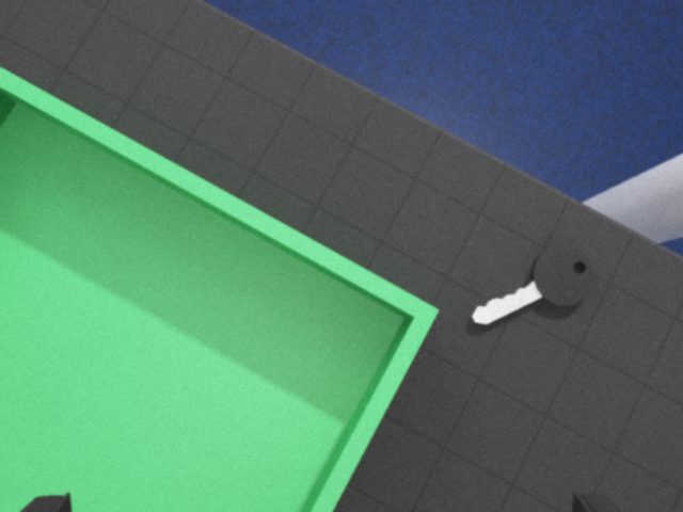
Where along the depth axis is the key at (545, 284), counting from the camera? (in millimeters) 184 millimeters.
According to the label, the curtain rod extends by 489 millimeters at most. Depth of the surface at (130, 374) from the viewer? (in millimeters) 177 millimeters.
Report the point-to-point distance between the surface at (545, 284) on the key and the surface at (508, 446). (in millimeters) 52 millimeters.
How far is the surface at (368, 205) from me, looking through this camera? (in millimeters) 189 millimeters.
